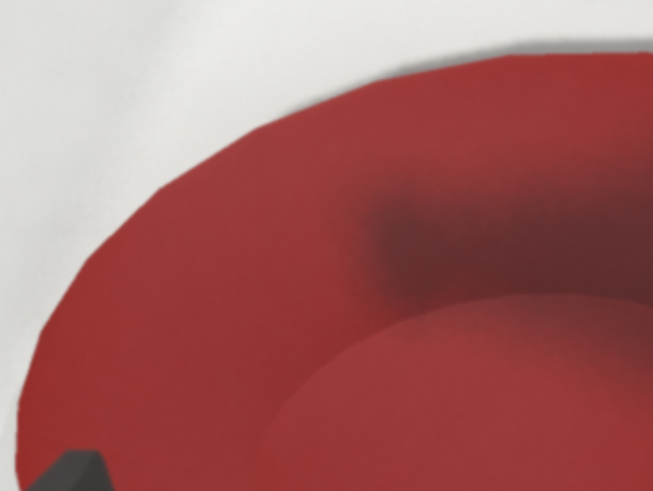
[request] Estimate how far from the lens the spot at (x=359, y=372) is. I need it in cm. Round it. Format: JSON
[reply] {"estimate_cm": 18}
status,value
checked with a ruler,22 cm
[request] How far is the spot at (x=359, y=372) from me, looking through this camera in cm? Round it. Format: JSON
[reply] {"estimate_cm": 22}
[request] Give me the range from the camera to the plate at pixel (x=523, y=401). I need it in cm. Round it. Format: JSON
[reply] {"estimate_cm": 22}
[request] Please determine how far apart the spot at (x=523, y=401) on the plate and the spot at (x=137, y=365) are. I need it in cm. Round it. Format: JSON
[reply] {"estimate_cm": 11}
